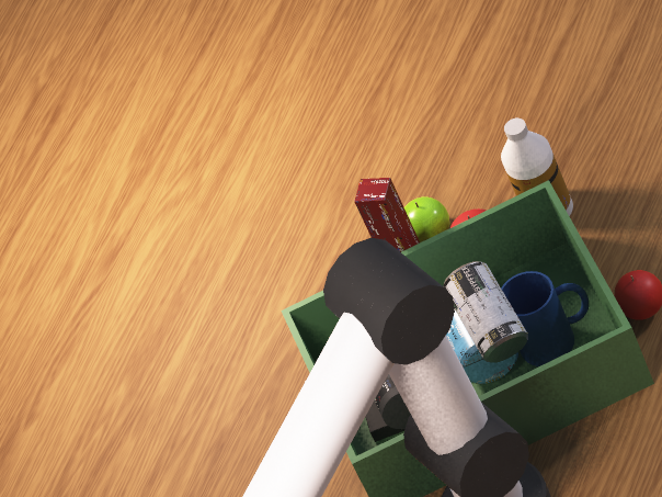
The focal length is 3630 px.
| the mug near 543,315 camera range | 476 cm |
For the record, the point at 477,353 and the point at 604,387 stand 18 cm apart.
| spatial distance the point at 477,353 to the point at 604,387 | 18 cm |
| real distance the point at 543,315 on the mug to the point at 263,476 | 59 cm |
